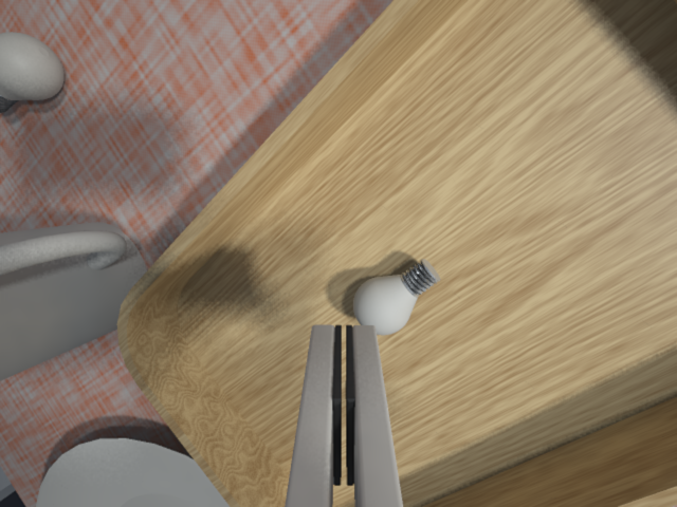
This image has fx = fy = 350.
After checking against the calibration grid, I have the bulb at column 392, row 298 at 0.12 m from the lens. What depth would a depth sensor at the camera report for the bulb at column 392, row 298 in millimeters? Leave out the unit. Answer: 120
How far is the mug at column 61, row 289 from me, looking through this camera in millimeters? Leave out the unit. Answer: 139
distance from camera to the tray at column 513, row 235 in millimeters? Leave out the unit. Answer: 122
